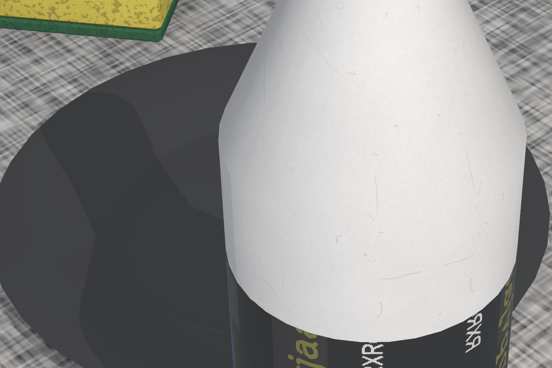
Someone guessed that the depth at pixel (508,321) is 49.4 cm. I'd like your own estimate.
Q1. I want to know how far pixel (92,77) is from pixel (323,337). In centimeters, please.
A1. 36.2 cm

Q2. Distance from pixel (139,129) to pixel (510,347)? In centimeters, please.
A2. 18.9 cm

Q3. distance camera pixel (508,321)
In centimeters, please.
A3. 43.6 cm

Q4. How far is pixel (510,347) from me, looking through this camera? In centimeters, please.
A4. 61.2 cm

